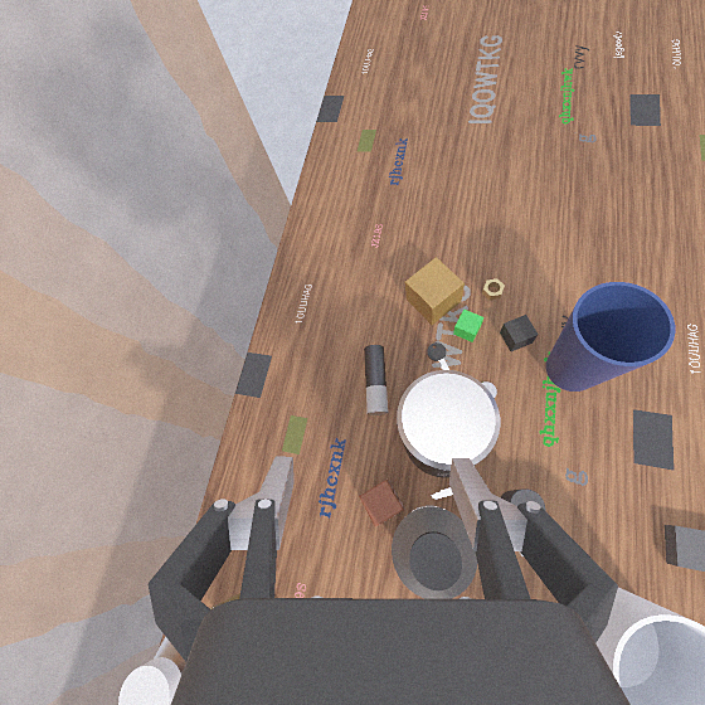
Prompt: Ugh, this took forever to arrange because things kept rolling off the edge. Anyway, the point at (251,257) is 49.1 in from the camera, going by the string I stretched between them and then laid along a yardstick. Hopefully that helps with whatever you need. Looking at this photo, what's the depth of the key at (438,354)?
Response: 20.4 in

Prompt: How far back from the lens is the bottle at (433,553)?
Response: 11.4 in

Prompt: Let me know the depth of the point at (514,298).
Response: 20.9 in

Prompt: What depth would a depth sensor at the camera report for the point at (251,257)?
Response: 49.1 in

